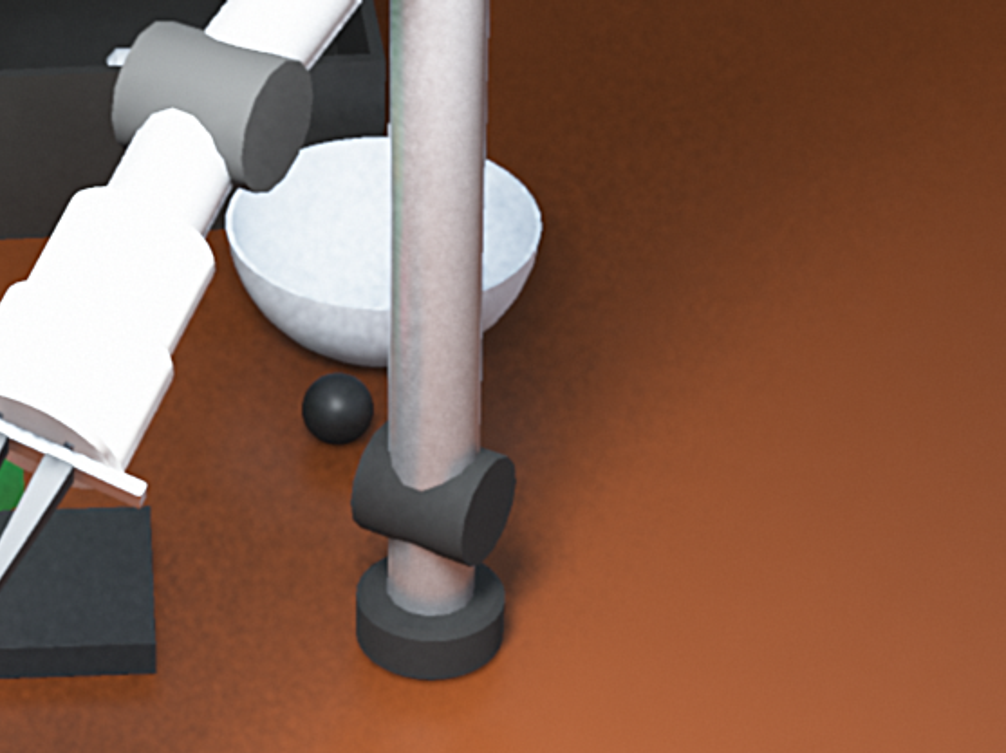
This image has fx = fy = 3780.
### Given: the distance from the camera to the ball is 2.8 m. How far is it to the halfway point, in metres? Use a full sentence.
Going by the figure you gave, it's 1.4 m.

